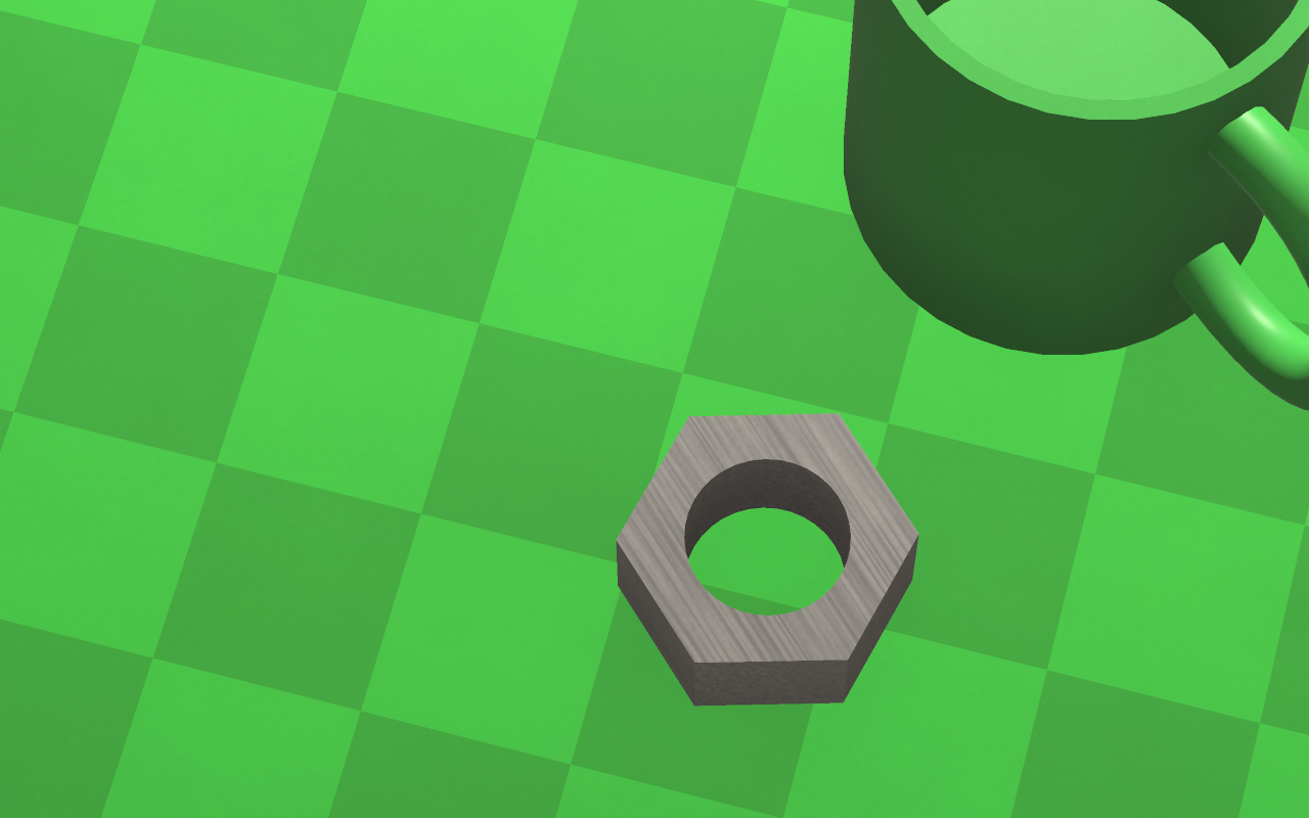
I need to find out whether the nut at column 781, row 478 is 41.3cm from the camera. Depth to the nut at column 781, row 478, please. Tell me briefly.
66.2cm or so.

